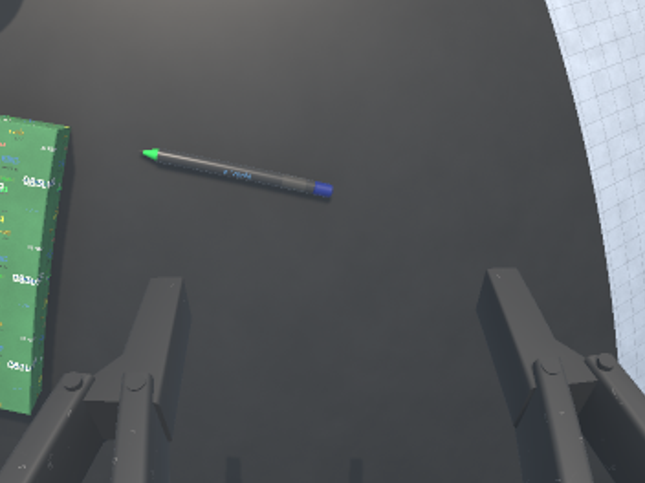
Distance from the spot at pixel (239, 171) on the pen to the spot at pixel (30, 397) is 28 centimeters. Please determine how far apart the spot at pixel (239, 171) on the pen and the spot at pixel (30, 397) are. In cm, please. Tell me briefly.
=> Straight line: 28 centimetres.
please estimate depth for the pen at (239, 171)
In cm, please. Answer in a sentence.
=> It's 47.3 centimetres away.
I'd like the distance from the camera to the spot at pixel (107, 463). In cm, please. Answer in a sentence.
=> The camera is 52.5 centimetres from the spot at pixel (107, 463).
